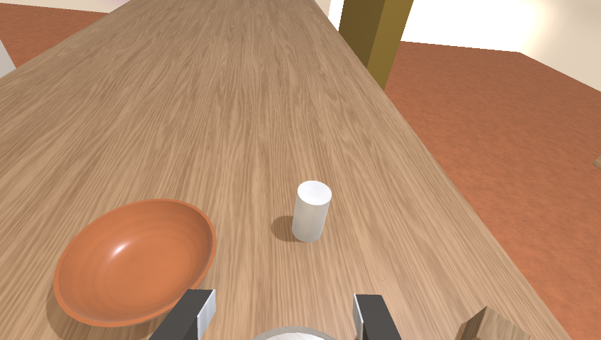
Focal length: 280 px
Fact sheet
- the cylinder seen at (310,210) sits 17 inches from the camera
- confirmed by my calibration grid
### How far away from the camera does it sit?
17 inches

